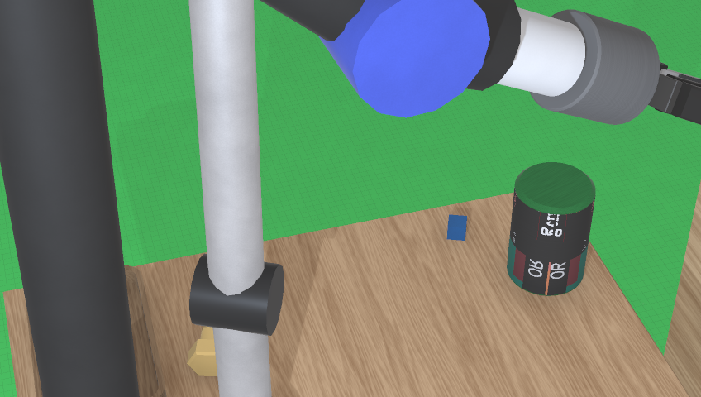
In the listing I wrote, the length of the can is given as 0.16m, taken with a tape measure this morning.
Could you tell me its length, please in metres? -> 0.16m
